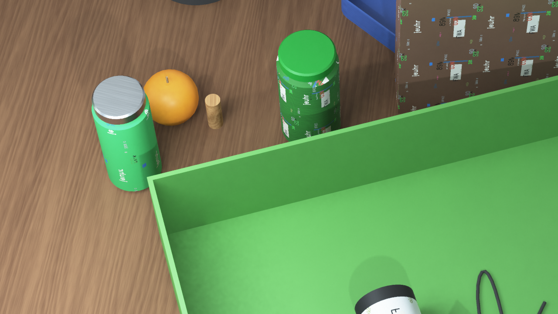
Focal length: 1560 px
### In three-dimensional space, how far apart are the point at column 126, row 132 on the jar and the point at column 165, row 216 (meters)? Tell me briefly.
Straight line: 0.1 metres.

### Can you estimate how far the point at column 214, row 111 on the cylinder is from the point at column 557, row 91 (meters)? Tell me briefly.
Close to 0.4 metres.

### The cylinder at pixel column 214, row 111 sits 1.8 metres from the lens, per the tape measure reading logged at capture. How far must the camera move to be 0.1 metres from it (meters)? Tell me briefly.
That would be 1.7 metres.

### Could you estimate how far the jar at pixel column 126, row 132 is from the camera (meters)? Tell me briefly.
1.7 metres from the camera.

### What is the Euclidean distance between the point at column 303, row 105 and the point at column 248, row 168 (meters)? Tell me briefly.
It comes to 0.1 metres.

